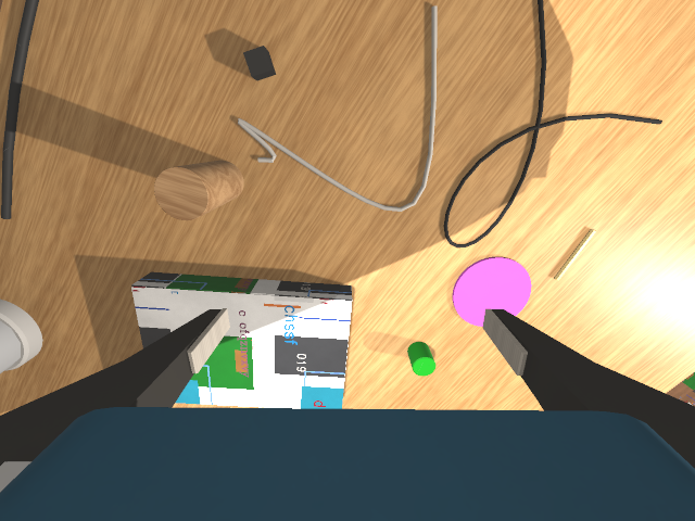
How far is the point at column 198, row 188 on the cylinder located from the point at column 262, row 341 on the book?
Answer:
0.179 metres or so.
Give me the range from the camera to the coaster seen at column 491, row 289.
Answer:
That's 0.348 metres.
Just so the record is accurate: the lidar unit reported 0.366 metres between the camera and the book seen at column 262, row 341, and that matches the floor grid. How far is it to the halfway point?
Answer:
Going by the figure you gave, it's 0.183 metres.
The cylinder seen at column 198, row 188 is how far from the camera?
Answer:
Depth: 0.246 metres.
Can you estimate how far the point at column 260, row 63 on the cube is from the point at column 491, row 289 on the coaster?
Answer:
0.35 metres
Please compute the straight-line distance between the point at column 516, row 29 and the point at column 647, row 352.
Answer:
It comes to 0.447 metres.
